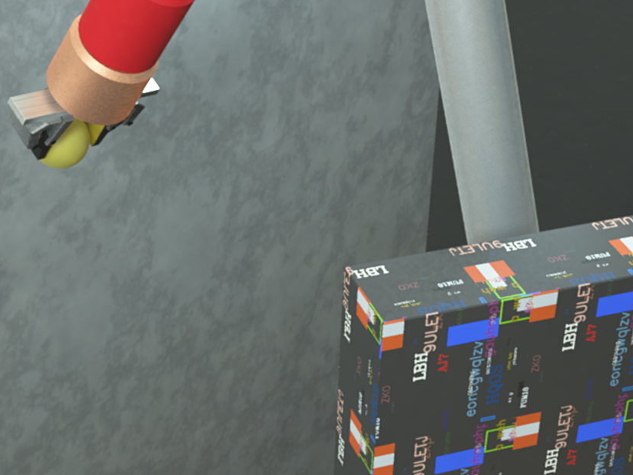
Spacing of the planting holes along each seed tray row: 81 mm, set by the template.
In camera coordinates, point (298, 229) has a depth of 1626 mm.
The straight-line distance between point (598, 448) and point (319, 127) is 697 mm.
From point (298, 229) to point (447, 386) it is 752 mm.
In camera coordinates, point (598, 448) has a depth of 959 mm.
